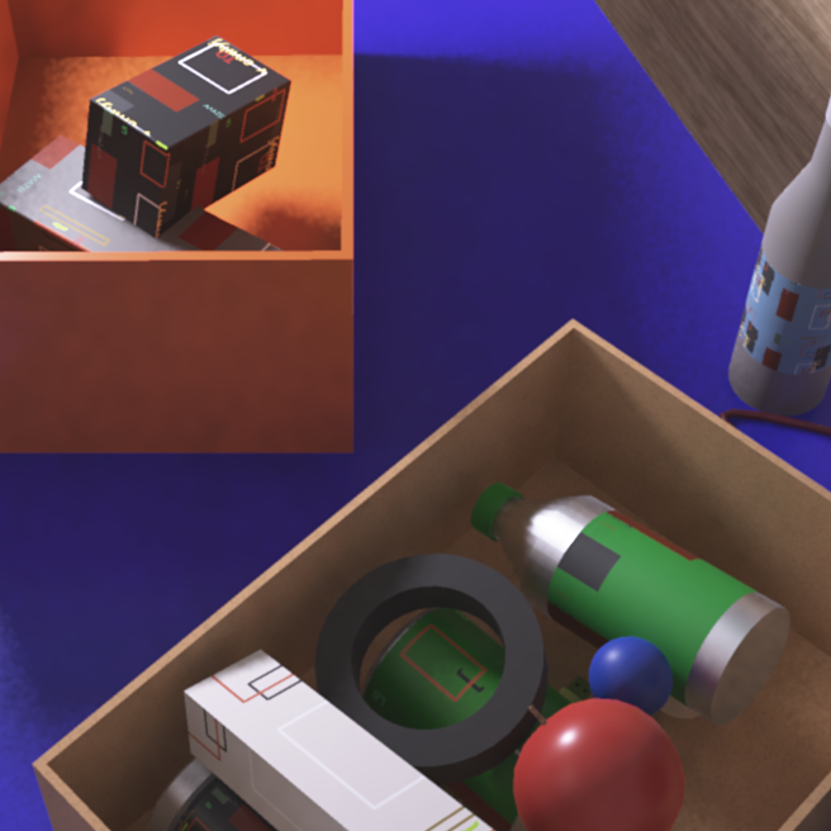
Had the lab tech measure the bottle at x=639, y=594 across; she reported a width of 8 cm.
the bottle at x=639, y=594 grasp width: 8 cm
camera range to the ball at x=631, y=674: 97 cm
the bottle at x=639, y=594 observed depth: 102 cm
